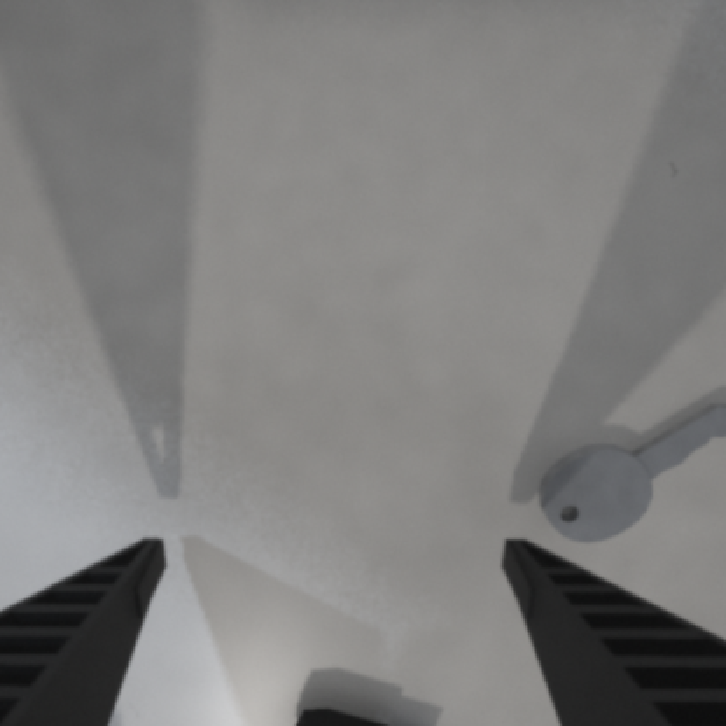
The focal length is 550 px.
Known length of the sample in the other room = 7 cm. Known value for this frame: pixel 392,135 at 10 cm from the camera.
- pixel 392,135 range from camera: 10 cm
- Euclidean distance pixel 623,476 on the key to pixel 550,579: 3 cm
